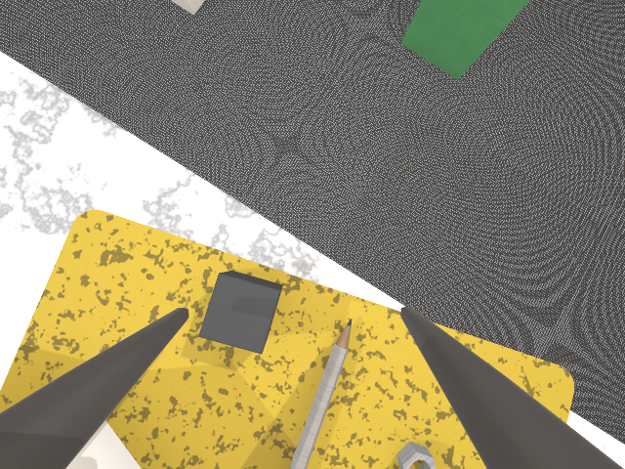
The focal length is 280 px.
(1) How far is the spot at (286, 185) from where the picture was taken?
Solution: 1049mm.
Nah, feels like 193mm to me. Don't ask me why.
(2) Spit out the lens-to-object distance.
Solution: 1049mm.
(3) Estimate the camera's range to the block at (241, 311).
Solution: 146mm.
